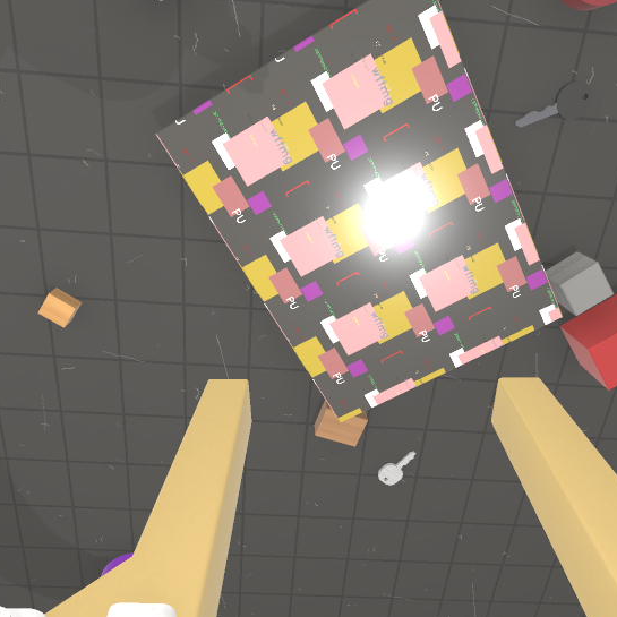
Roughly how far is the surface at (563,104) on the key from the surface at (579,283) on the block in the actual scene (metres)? 0.133 meters
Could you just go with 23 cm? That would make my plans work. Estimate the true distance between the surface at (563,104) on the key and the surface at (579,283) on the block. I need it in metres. 0.133 meters
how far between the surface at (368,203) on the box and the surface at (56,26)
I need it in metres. 0.244 meters
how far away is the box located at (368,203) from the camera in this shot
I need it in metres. 0.335 meters
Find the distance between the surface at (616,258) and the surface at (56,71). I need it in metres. 0.453 meters
